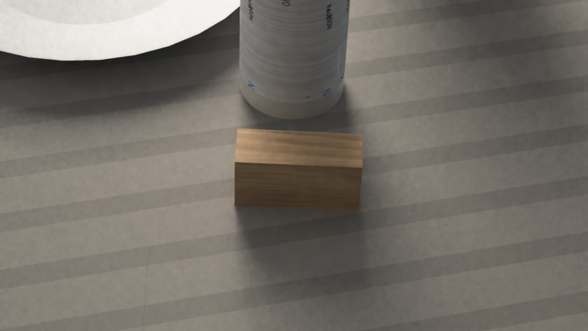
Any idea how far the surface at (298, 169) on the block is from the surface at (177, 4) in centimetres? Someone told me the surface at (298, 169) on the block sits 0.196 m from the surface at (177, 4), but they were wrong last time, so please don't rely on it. About 20.2 cm.
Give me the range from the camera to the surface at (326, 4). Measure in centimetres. About 94.8 cm.
